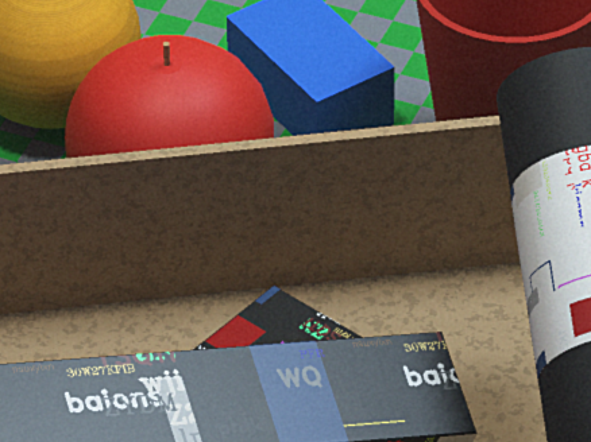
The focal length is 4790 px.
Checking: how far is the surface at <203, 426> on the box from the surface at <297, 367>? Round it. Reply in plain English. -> The distance from the surface at <203, 426> on the box to the surface at <297, 367> is 5cm.
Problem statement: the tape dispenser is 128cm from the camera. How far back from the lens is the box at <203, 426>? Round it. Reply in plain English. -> Along the camera's viewing axis, the box at <203, 426> is 170cm out.
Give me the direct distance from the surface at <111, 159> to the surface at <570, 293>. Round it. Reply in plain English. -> In the real scene, the surface at <111, 159> and the surface at <570, 293> are separated by 21cm, point to point.
